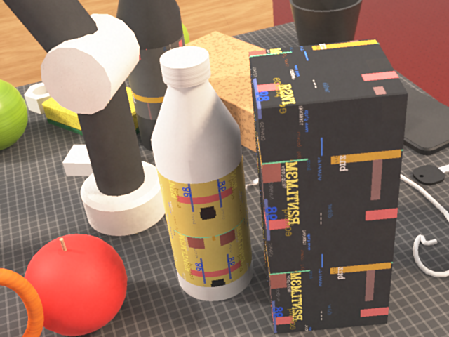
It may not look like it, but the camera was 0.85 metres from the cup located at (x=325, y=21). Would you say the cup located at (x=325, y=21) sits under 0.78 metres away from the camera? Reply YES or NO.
NO
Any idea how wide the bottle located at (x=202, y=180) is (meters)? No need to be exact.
0.07 metres
